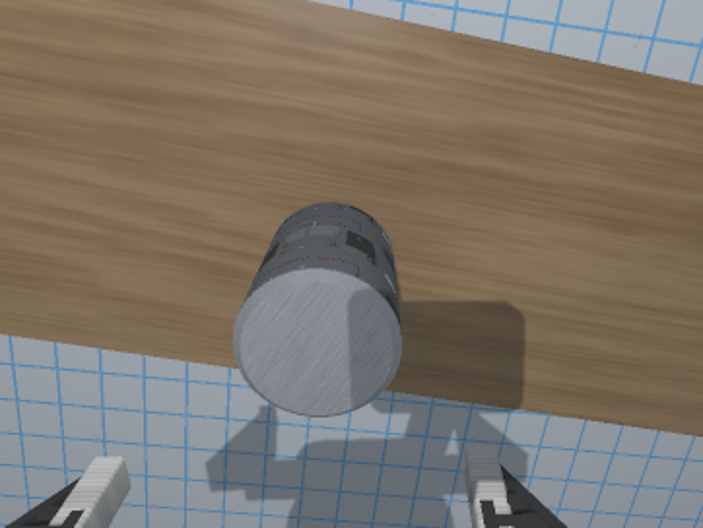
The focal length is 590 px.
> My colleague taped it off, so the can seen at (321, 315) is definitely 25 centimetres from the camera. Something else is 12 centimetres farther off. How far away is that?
37 centimetres
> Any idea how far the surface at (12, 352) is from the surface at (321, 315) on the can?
24.8 centimetres
